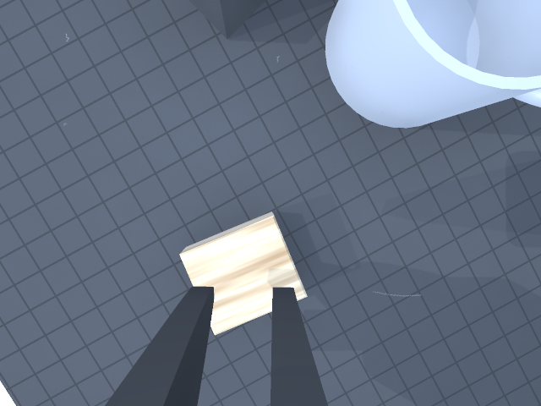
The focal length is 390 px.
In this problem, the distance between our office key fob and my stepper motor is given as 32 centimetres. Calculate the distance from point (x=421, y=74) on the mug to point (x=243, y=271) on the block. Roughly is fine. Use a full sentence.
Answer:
Measured point to point, point (x=421, y=74) on the mug and point (x=243, y=271) on the block are 10 centimetres apart.
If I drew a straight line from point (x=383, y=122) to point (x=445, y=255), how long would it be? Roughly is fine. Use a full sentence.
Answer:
From point (x=383, y=122) to point (x=445, y=255) it is 7 centimetres.
